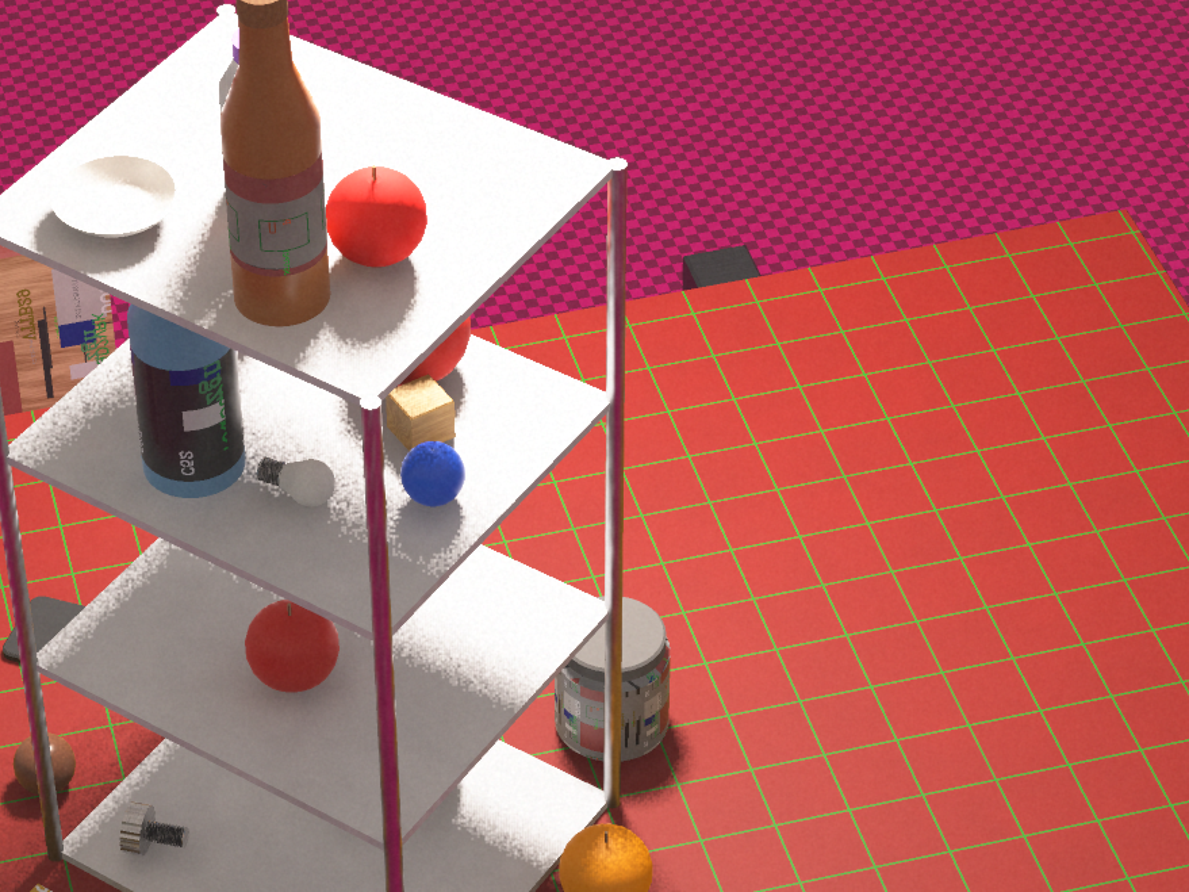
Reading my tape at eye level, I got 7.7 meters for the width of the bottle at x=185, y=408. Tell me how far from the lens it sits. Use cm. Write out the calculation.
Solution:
7.7 meters can't be right, so I'll go by the picture.
Real span ≈ 6.9 cm
Opposite edges: (135, 404), (240, 393)
Apparent span = √((240 − 135)² + (404 − 393)²) = 106 px
Focal length ≈ 3650 px
Distance from the camera = focal length × real span / apparent span = 3650 × 6.9 / 106 = 237.6 cm
